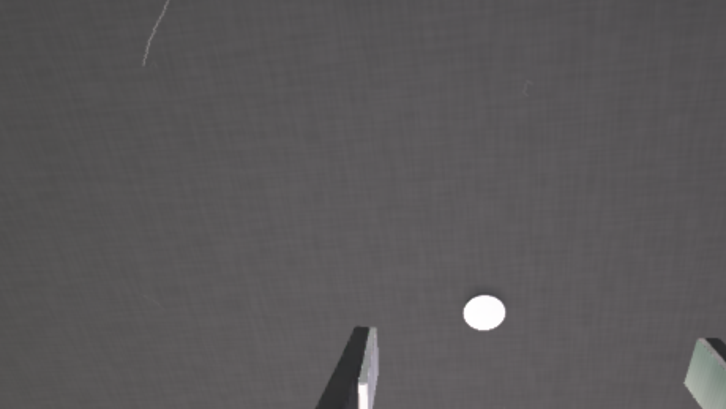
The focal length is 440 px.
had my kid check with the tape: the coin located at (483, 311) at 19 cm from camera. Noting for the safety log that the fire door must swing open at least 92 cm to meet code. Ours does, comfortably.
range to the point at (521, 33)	15 cm.
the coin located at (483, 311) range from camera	19 cm.
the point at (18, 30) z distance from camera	18 cm.
